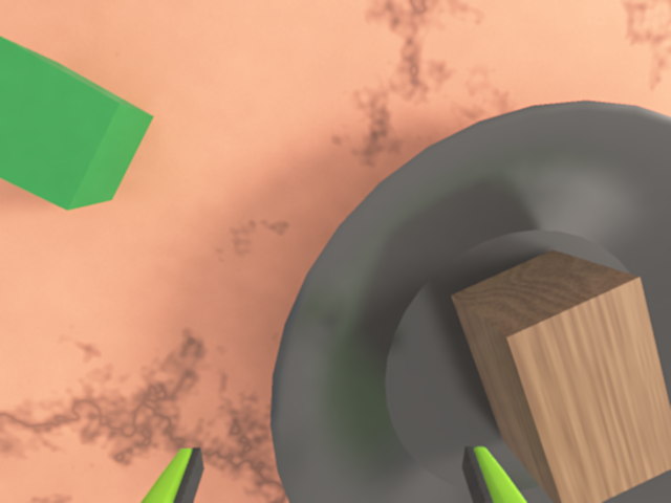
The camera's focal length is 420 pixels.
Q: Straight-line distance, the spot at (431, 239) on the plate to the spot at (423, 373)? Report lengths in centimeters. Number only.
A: 5
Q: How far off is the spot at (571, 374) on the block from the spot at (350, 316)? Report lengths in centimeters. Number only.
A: 6.4
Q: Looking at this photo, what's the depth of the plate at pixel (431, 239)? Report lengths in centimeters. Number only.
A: 13.5
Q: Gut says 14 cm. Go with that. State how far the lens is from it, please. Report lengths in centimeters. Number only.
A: 13.5
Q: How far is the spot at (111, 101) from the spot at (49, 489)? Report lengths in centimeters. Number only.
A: 13.4
